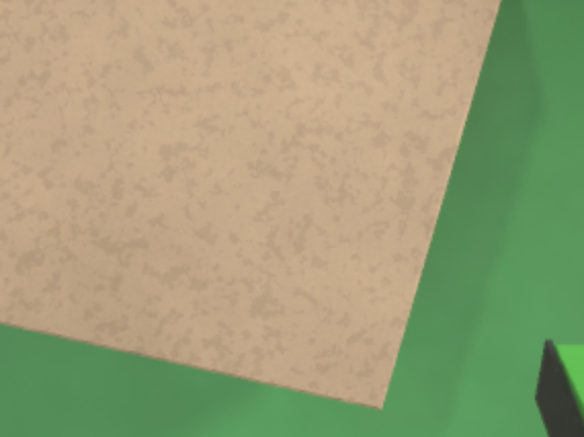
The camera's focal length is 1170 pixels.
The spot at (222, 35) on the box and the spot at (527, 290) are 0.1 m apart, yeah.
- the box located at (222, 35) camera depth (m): 0.187
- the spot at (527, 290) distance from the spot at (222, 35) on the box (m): 0.1
